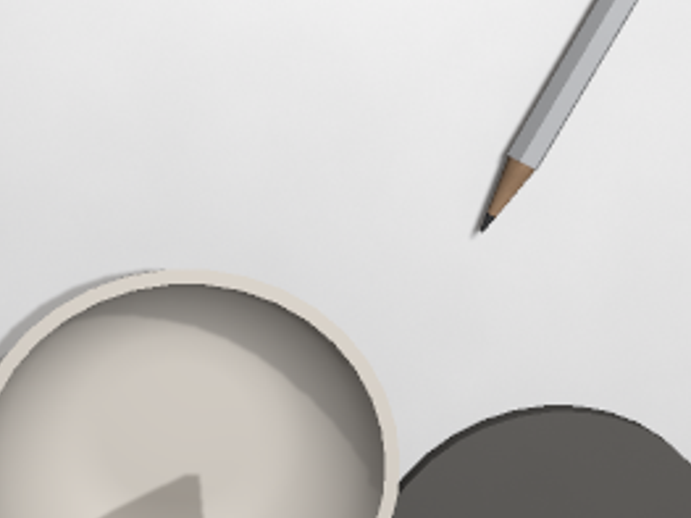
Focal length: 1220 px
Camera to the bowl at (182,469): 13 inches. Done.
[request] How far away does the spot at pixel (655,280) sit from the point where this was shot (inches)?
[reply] roughly 13.6 inches
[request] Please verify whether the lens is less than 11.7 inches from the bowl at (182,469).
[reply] no
